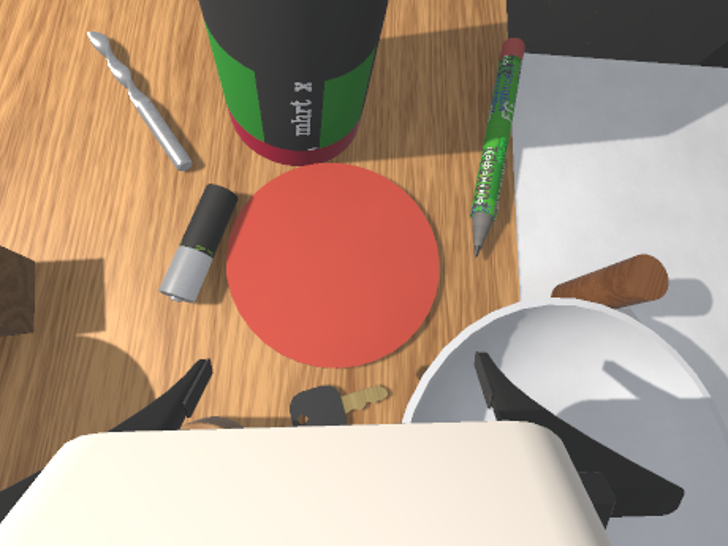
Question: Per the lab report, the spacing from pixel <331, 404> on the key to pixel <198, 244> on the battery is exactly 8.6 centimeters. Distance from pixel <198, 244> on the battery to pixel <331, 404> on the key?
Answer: 8.6 centimeters.

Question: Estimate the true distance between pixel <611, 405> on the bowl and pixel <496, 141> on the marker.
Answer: 13.8 centimeters.

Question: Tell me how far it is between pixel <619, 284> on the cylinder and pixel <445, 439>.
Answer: 14.4 centimeters.

